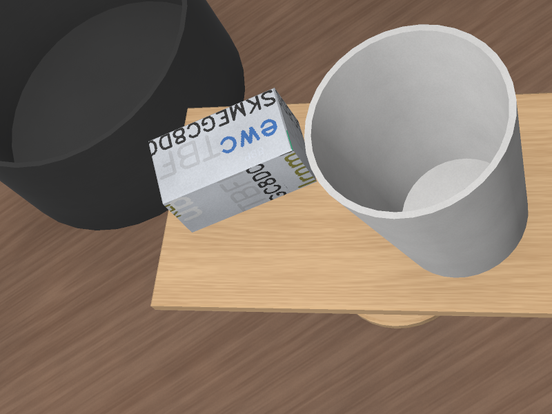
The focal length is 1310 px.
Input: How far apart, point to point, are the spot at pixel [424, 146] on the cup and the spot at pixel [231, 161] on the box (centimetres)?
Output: 9.5 centimetres
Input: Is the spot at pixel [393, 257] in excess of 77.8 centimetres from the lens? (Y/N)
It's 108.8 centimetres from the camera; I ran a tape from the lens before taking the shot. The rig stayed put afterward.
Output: Y
